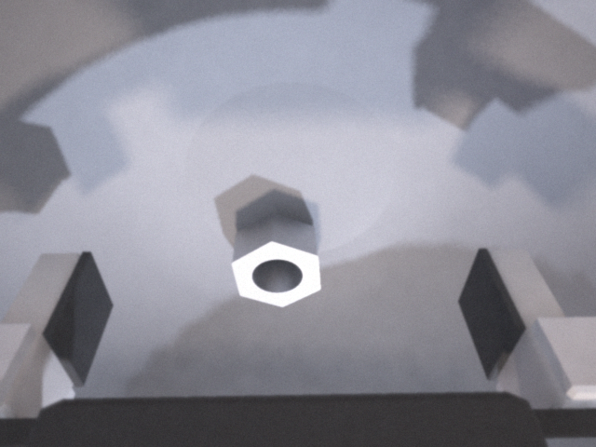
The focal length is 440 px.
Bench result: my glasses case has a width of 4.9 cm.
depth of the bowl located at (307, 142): 15.3 cm
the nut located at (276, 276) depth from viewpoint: 18.4 cm
